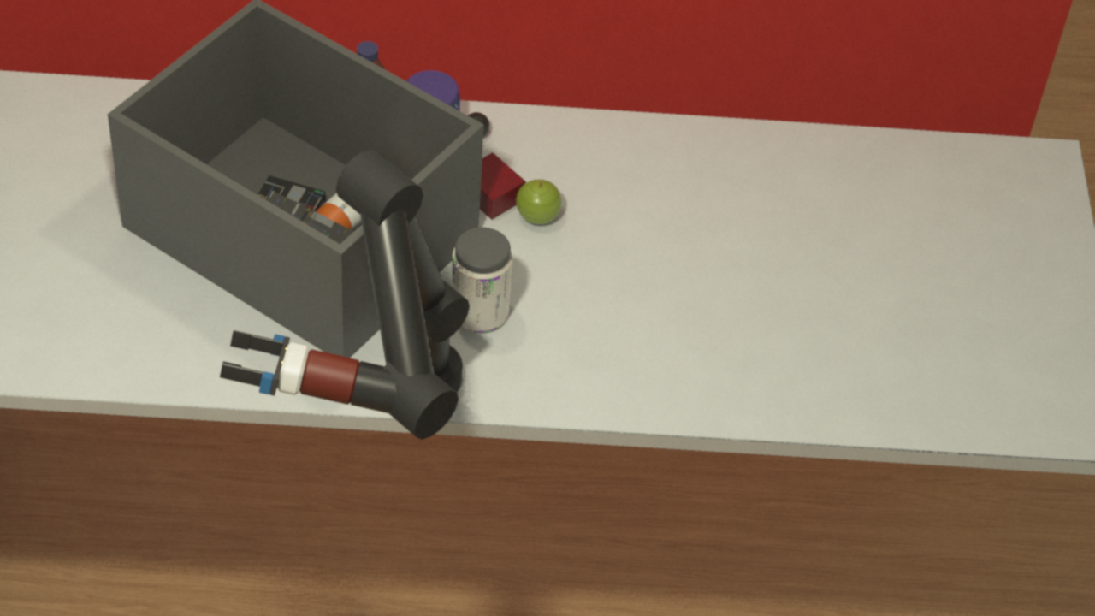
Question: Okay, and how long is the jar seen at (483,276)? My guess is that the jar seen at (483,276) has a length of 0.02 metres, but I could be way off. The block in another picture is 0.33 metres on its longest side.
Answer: 0.15 metres.

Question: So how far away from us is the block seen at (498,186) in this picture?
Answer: 3.09 metres.

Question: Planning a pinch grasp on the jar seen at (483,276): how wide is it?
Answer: 0.08 metres.

